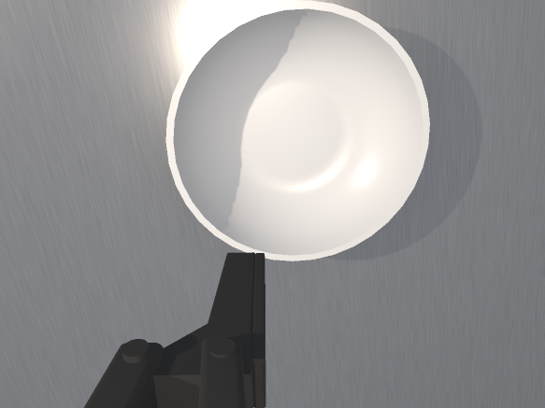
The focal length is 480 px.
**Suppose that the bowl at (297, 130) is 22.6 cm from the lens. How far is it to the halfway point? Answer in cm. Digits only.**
11.3

